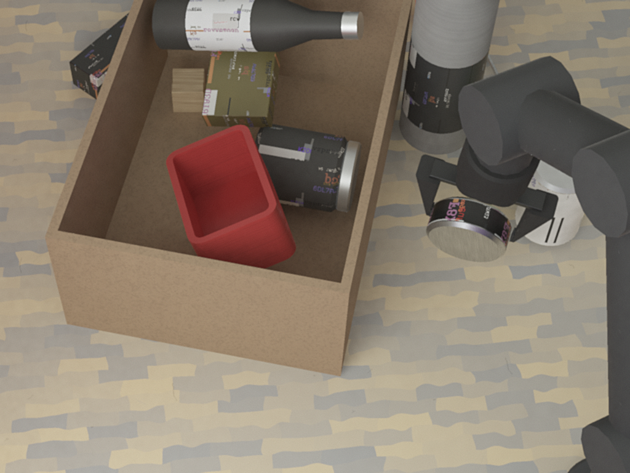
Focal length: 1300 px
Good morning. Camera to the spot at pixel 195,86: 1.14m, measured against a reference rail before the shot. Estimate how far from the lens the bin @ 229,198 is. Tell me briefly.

In camera coordinates, the bin @ 229,198 has a depth of 1.04m.

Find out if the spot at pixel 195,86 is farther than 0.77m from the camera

yes

